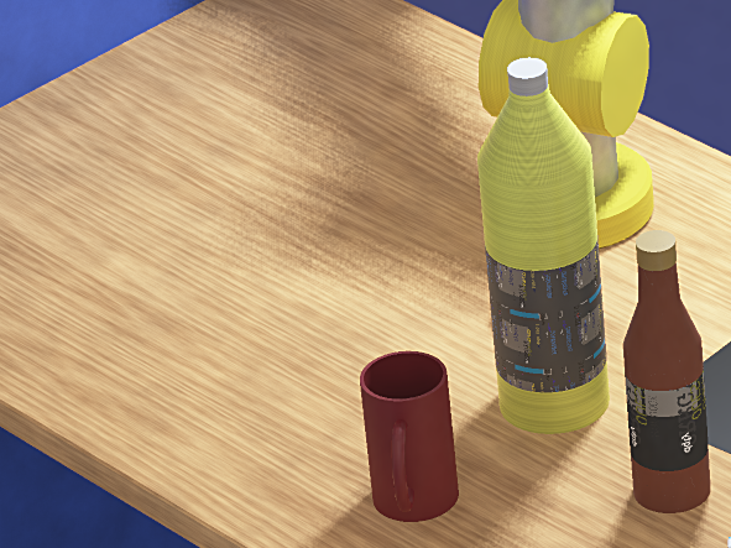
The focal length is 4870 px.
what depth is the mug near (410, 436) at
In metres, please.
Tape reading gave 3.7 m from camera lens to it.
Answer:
3.7 m
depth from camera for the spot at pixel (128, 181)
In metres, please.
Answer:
4.19 m
